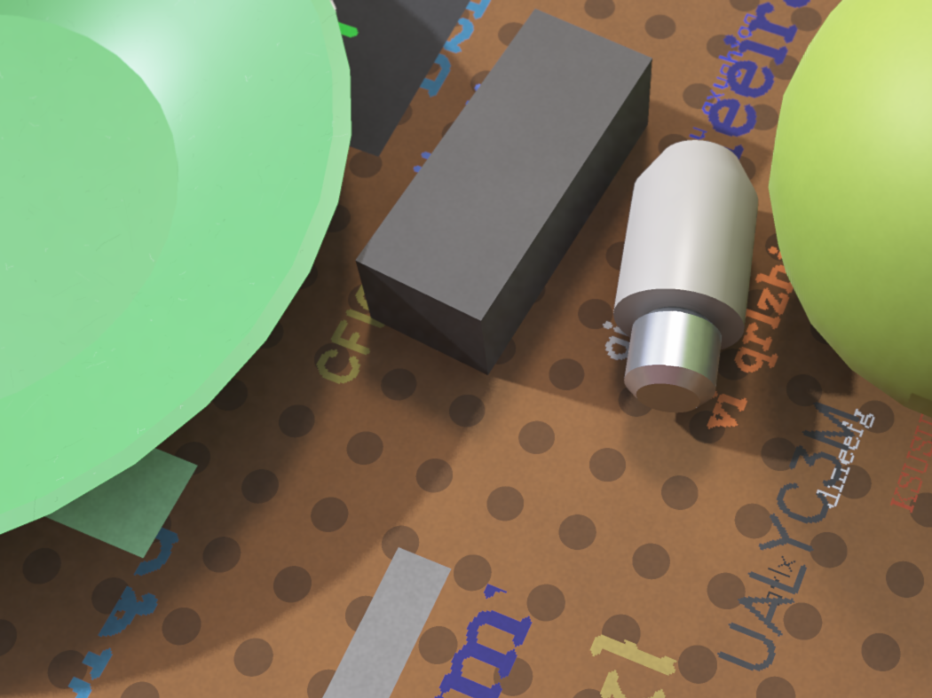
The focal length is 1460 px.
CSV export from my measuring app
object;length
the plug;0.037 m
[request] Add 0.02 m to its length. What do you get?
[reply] 0.057 m
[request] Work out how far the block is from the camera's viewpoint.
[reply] 0.191 m
